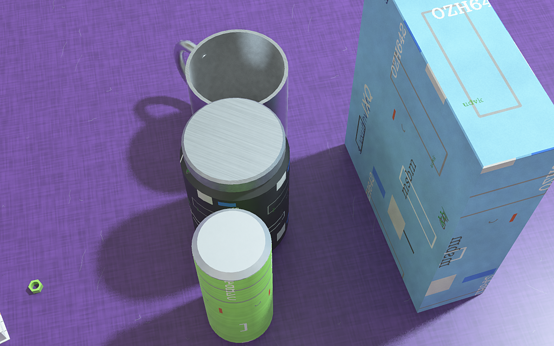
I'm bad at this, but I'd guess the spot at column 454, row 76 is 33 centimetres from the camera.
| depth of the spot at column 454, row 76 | 44 centimetres. |
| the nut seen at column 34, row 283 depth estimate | 61 centimetres. |
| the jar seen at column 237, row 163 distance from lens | 52 centimetres. |
